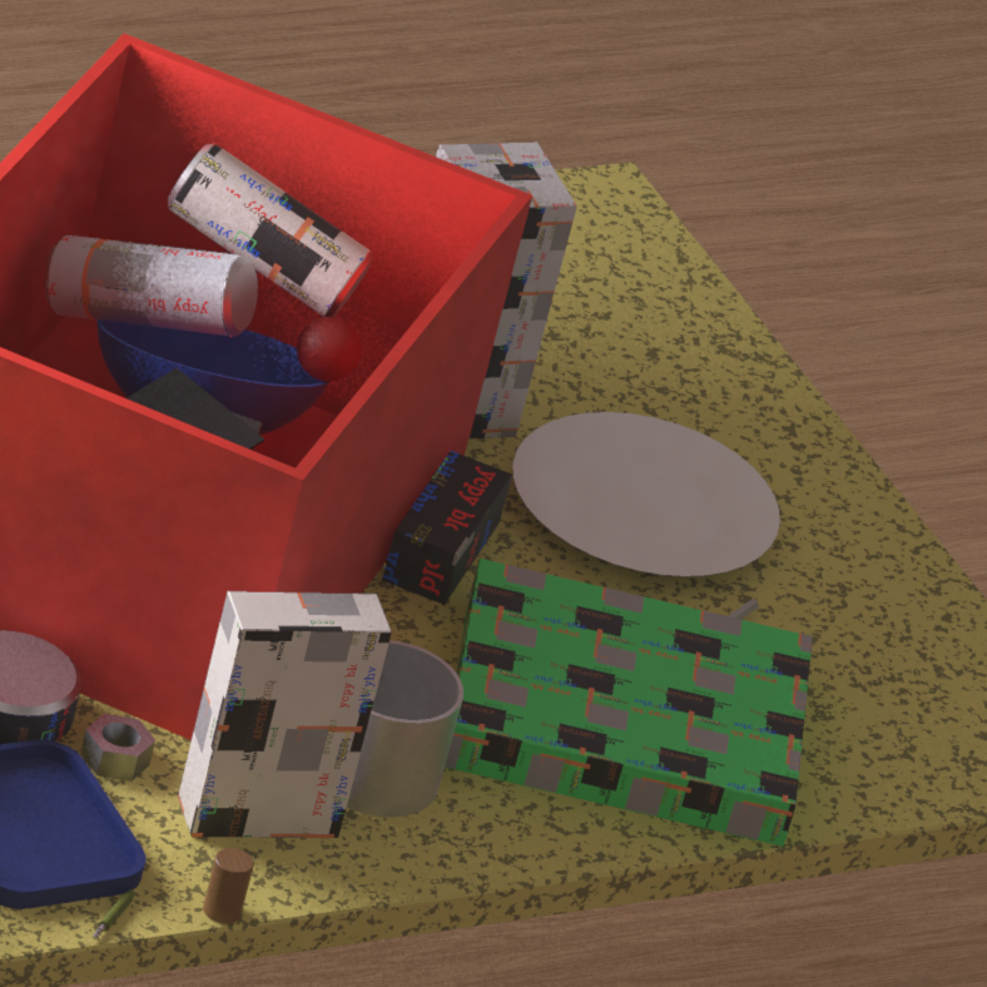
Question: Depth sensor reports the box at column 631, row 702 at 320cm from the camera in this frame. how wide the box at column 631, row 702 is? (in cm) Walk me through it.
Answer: Distance from the camera ≈ 320.0 cm, as given
Opposite edges: (459, 662), (801, 742)
Apparent span = √((801 − 459)² + (742 − 662)²) = 351 px
Focal length ≈ 6990 px
Real span = distance from the camera × apparent span / focal length = 320.0 × 351 / 6990 = 16.1 cm
